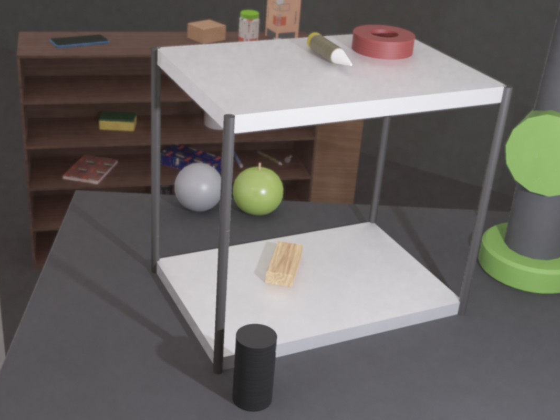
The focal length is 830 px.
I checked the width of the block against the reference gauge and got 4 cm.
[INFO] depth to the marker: 106 cm
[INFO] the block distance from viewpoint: 119.5 cm
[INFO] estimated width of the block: 4 cm
